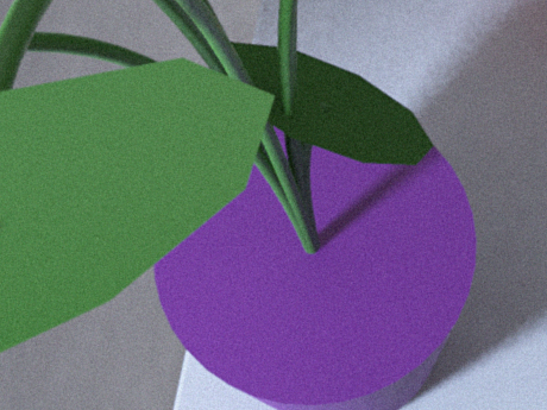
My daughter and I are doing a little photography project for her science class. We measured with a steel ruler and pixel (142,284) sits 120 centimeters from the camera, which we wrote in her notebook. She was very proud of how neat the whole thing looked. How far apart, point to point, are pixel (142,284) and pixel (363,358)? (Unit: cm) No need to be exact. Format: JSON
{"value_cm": 76}

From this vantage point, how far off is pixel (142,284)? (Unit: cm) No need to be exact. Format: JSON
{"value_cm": 120}

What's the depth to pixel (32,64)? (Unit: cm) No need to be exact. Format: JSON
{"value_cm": 91}

